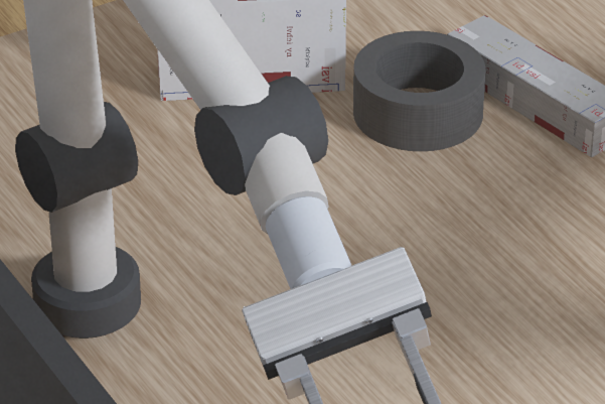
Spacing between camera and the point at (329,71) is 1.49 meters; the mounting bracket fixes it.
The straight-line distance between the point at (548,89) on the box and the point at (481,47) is 0.06 meters.
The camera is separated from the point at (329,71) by 1.49 meters.
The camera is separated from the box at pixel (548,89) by 1.45 meters.
